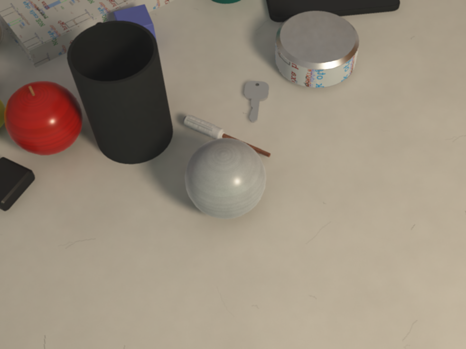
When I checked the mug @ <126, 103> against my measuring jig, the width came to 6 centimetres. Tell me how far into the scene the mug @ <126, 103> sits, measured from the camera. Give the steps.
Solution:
Physical size = 6.0 cm (as stated)
Edges: (81, 100), (164, 83)
Apparent size = √((164 - 81)² + (100 - 83)²) = 85 px
Focal length ≈ 600 px
Distance = focal length × physical size / apparent size = 600 × 6.0 / 85 = 42.4 cm
